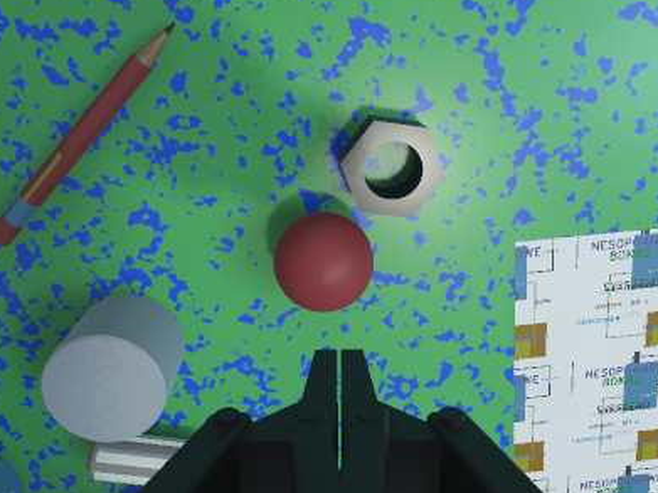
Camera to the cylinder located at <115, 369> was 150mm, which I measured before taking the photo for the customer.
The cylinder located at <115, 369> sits 150mm from the camera.
